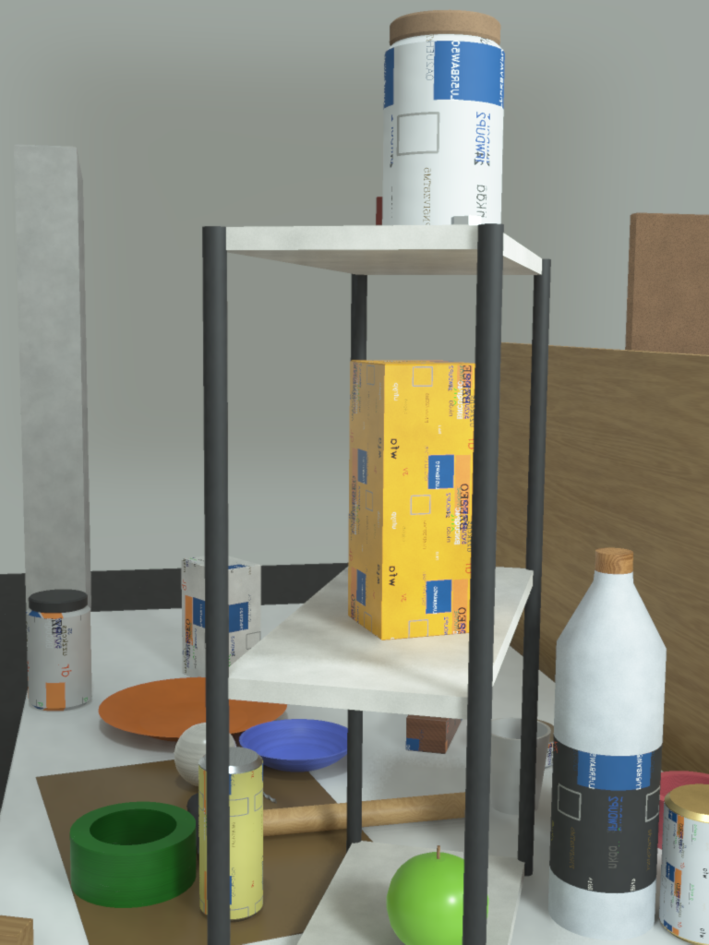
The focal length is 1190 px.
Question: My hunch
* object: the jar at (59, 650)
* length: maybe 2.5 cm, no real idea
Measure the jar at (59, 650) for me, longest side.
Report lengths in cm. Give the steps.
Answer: Distance from the camera: about 151.0 cm
Endpoints: (57, 590), (60, 711)
Size in the image = sqrt((60 - 57)^2 + (711 - 590)^2) = 121 px
Actual size = distance from the camera * size in the image / focal length = 151.0 * 121 / 1190 = 15.4 cm
